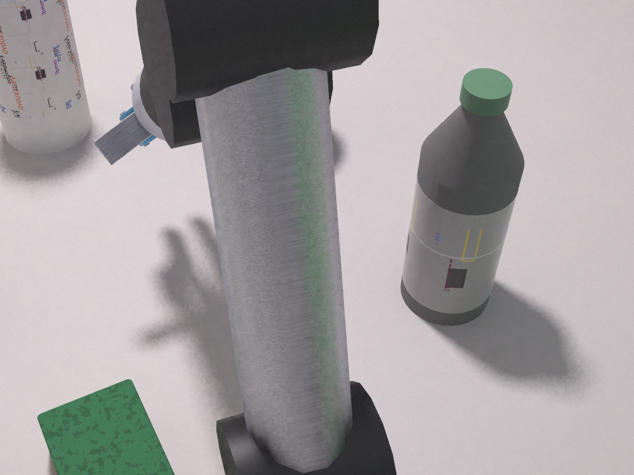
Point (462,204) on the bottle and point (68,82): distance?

36 centimetres

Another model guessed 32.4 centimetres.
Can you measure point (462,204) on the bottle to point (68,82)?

36 centimetres

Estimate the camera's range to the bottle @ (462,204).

57.7 centimetres

